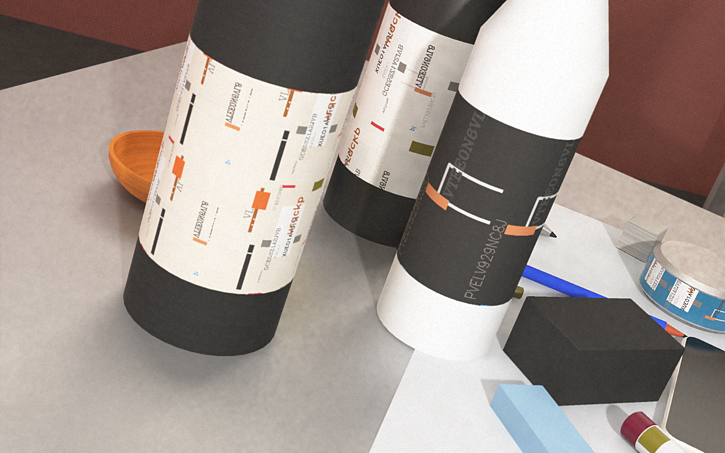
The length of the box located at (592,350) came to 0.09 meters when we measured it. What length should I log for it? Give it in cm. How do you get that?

Physical size = 9.0 cm, as given
There's nothing to calculate: the length is 9.0 cm.
